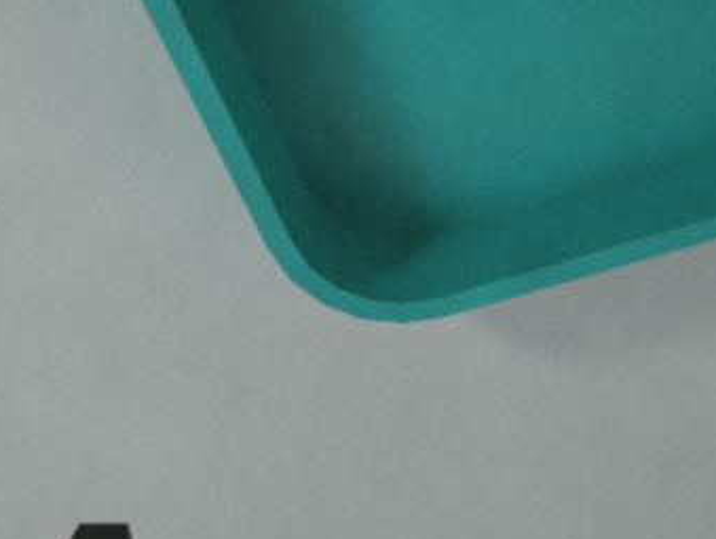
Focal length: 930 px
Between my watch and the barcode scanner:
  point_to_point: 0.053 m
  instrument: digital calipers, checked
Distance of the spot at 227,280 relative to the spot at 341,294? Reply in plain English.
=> I get 0.045 m.
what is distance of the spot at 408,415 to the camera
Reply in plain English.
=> The camera is 0.258 m from the spot at 408,415.
